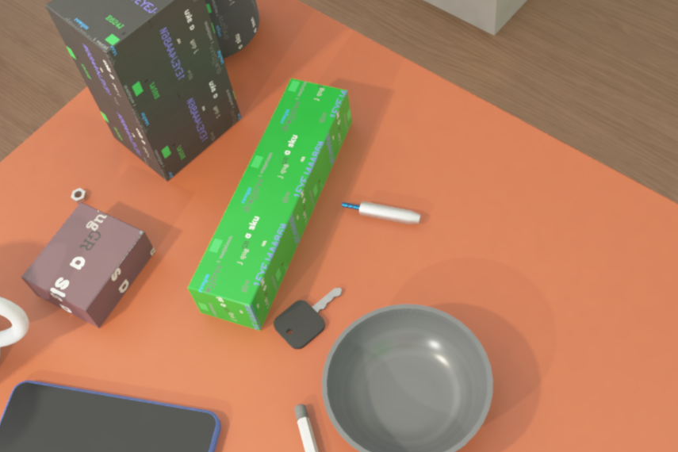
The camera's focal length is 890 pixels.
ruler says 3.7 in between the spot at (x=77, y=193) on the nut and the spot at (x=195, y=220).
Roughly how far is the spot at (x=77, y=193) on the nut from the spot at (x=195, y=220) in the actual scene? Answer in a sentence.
Taking depth into account, the spot at (x=77, y=193) on the nut and the spot at (x=195, y=220) are 3.7 in apart.
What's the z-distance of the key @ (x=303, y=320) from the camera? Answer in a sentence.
The range from the camera to the key @ (x=303, y=320) is 22.8 in.
